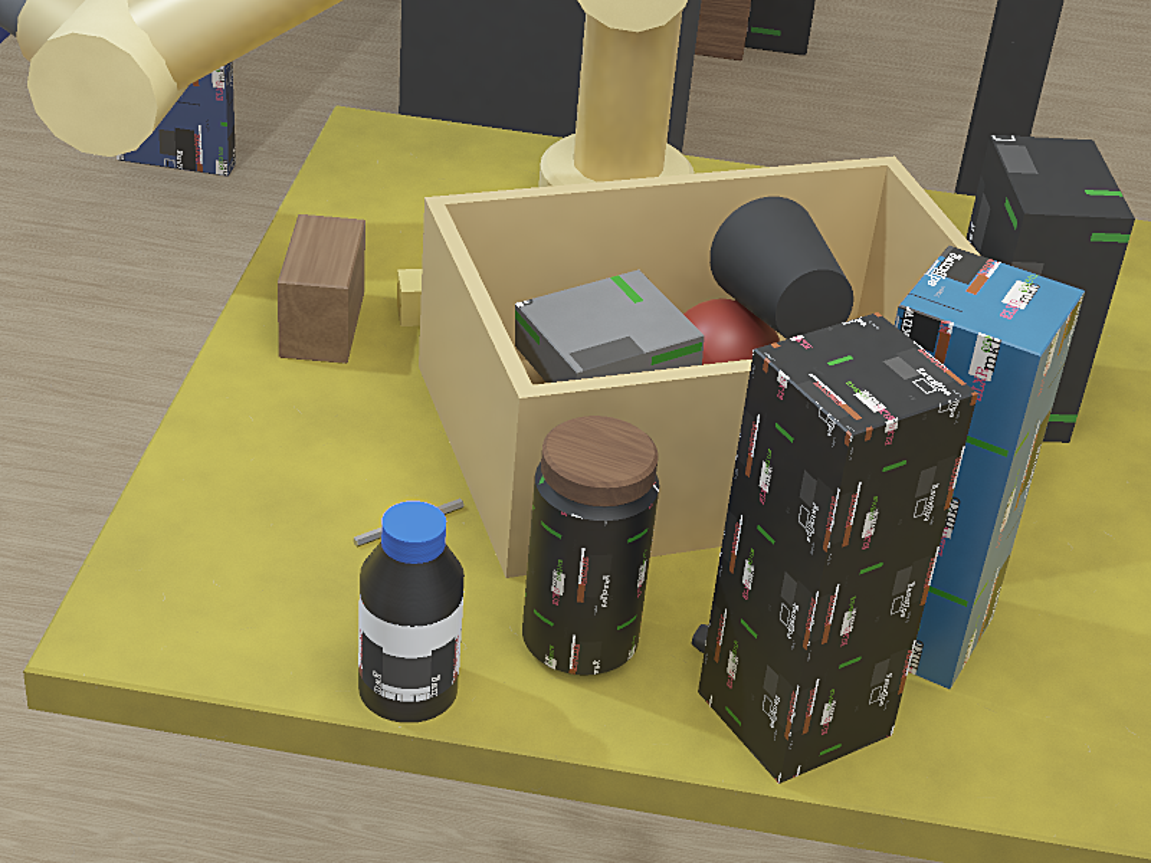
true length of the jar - 13.3 centimeters
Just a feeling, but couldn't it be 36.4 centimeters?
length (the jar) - 13.3 centimeters
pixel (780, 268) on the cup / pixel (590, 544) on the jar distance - 23.5 centimeters
